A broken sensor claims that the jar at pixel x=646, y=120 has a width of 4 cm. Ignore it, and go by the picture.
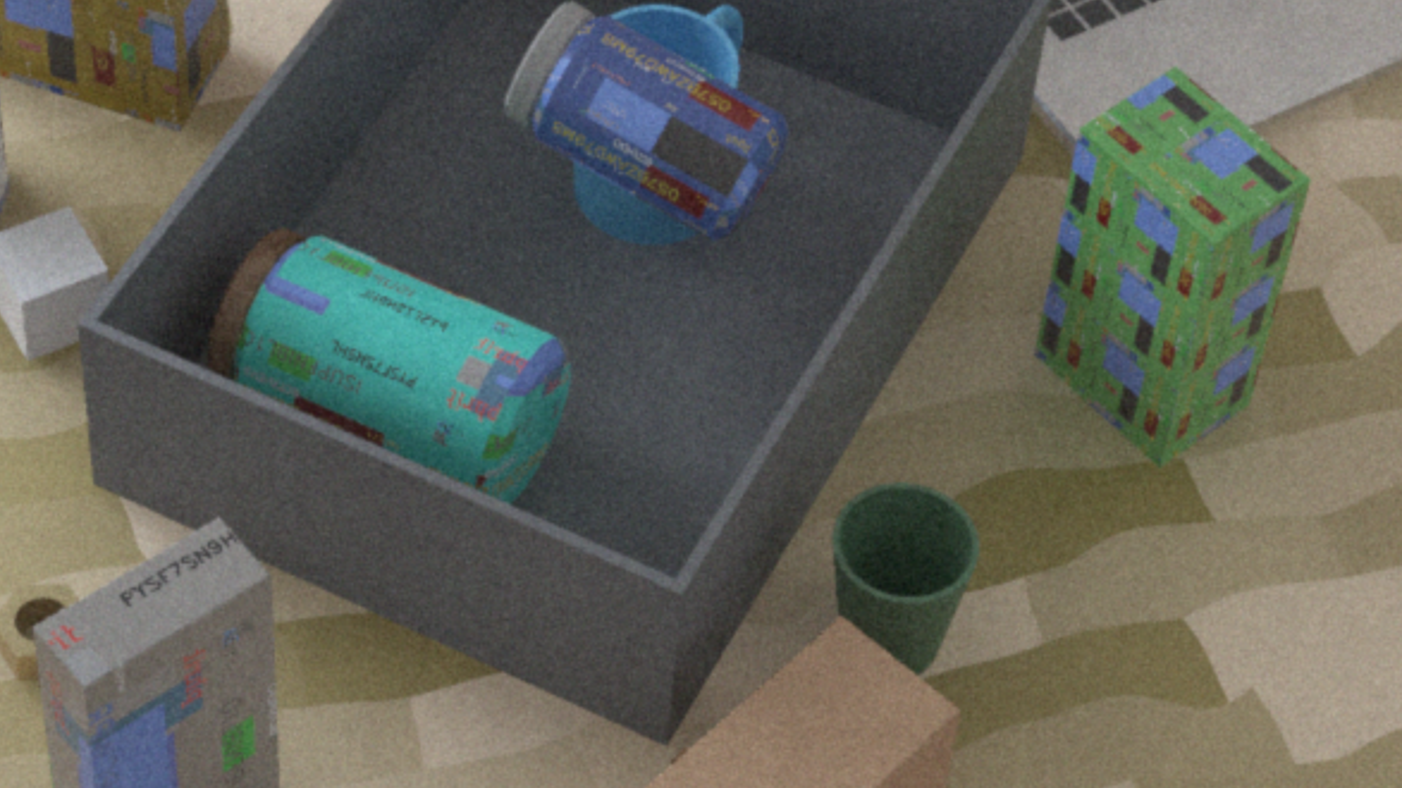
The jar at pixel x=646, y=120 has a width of 6 cm.
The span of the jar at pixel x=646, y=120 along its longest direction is 12 cm.
